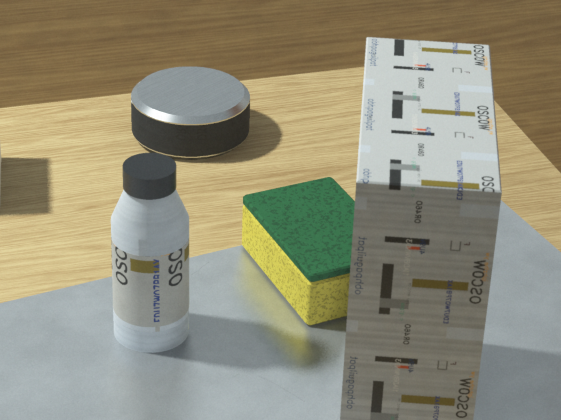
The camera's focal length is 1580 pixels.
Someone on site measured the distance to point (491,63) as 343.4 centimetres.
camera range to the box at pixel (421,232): 77.2 centimetres
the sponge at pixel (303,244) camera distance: 101.8 centimetres
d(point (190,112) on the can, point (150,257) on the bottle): 25.1 centimetres
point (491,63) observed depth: 343.4 centimetres
